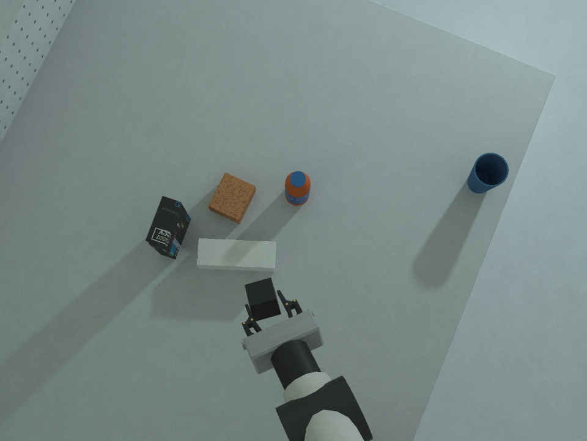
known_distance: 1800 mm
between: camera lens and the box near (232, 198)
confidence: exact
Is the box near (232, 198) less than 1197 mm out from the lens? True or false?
False.
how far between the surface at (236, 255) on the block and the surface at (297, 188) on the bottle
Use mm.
200 mm
